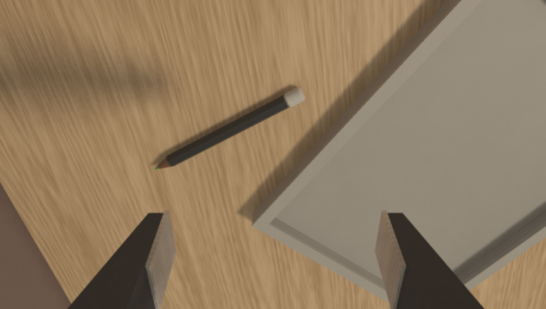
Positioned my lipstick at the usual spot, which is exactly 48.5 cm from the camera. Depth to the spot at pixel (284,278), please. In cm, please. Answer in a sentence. The depth is 30.2 cm.
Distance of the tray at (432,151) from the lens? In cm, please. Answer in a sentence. It's roughly 24.4 cm from the lens.
